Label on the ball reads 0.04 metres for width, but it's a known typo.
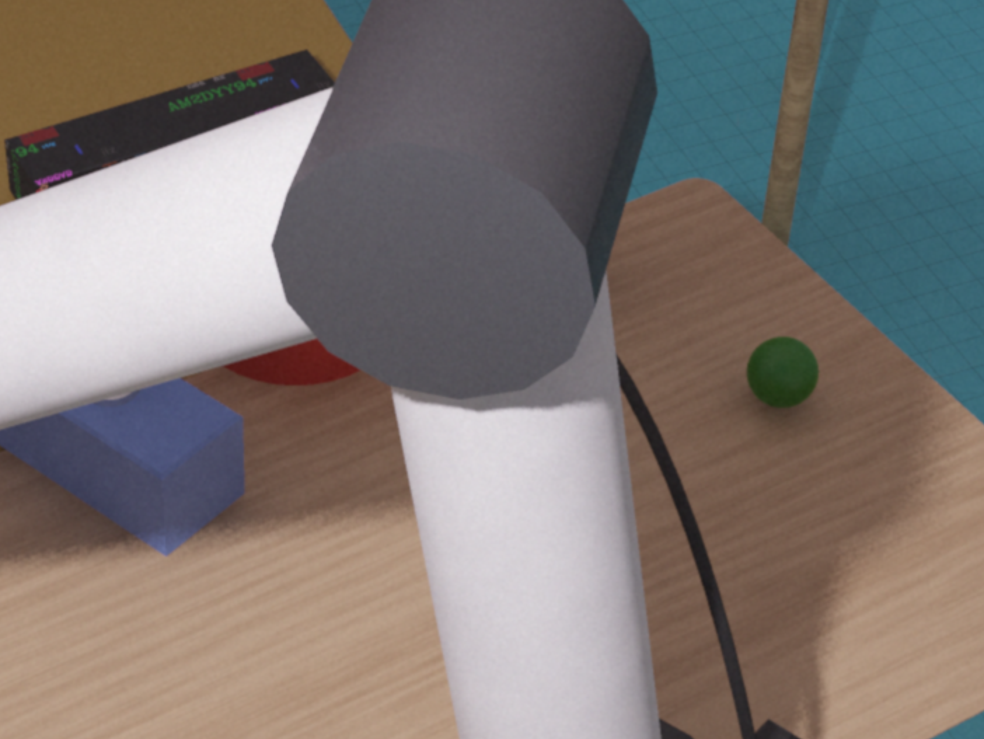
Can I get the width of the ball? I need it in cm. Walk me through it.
Distance from the camera ~ 133.7 cm
Edge pixels: (746, 372), (817, 372)
Apparent size = 817 - 746 = 71 px
Focal length ~ 2590 px
True size = distance from the camera * apparent size / focal length = 133.7 * 71 / 2590 = 3.7 cm
